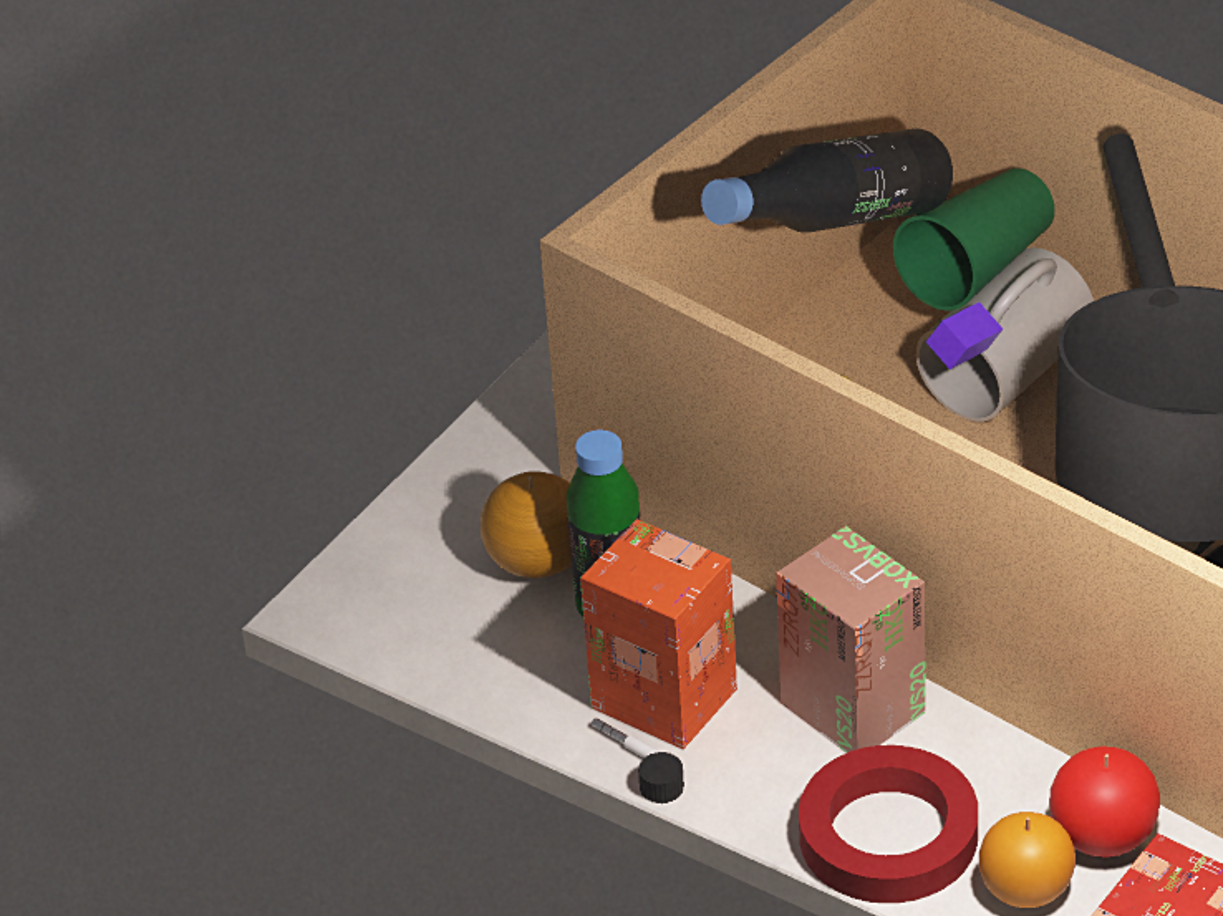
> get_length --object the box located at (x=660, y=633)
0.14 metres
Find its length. 0.14 metres.
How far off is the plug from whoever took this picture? 2.52 metres.
